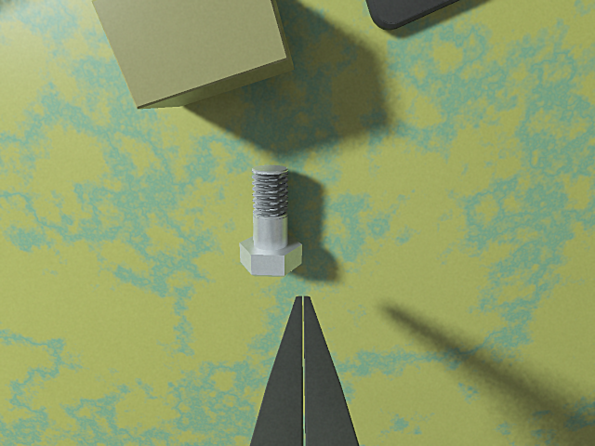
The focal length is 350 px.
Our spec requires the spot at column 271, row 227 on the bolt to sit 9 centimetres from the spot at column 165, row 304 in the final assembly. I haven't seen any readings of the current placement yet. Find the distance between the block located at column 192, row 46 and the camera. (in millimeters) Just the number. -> 135
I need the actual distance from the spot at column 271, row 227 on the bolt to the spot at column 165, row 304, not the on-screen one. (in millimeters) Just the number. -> 103
